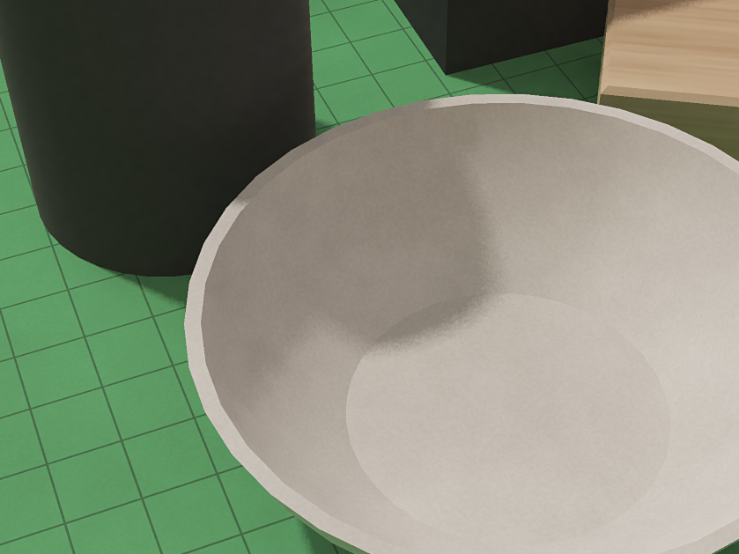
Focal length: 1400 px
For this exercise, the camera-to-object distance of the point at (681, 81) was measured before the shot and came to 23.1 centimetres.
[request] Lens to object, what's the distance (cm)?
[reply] That's 23.1 centimetres.
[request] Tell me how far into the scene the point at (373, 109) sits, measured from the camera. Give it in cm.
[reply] It's 25.4 centimetres away.
